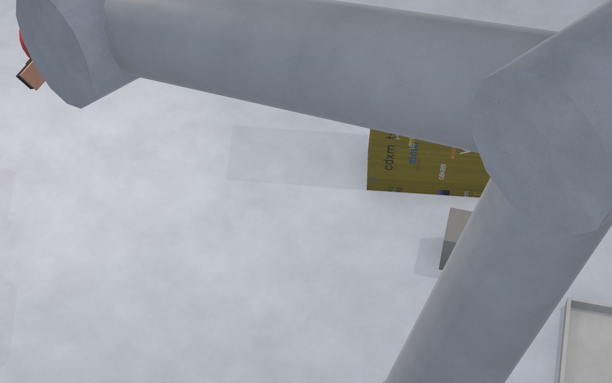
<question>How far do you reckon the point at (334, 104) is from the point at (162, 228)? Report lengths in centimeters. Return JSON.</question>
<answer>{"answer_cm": 62.7}</answer>
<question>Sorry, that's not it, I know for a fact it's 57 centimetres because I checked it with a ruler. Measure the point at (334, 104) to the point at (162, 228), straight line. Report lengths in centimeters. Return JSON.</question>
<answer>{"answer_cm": 57}</answer>
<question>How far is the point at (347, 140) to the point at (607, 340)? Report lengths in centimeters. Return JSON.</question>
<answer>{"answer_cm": 35.3}</answer>
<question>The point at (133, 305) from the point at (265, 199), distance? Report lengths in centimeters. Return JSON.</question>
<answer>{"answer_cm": 18.5}</answer>
